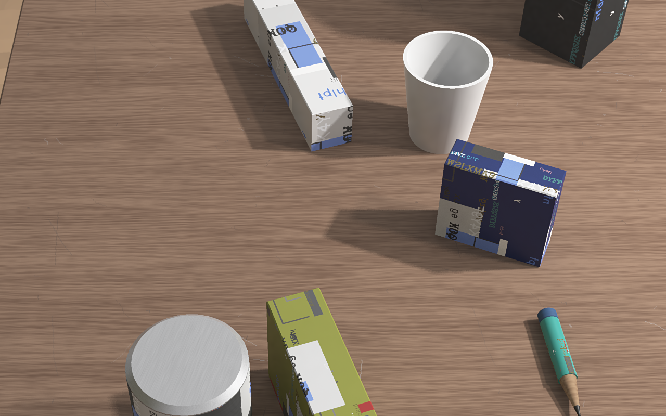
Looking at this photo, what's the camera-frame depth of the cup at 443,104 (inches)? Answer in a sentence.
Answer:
Seen from the camera, the cup at 443,104 lies at a depth of 36.2 inches.
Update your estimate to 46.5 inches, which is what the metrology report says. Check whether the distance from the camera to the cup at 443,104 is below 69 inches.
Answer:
yes
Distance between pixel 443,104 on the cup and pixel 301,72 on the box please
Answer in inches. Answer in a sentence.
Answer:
A straight line from pixel 443,104 on the cup to pixel 301,72 on the box would be 6.6 inches long.
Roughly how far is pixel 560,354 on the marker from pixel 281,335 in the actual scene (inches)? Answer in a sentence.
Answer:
The Euclidean distance from pixel 560,354 on the marker to pixel 281,335 measures 10.7 inches.
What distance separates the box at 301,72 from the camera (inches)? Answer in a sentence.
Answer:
Seen from the camera, the box at 301,72 lies at a depth of 49.2 inches.
